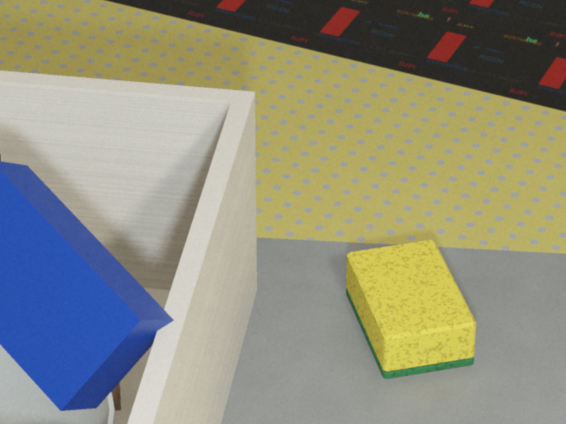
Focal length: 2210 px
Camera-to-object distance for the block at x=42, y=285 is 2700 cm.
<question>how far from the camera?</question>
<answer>It looks closer to 127 cm, so I'd double-check that 2700 cm.</answer>
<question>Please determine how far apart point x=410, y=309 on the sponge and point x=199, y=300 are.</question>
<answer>about 22 cm</answer>
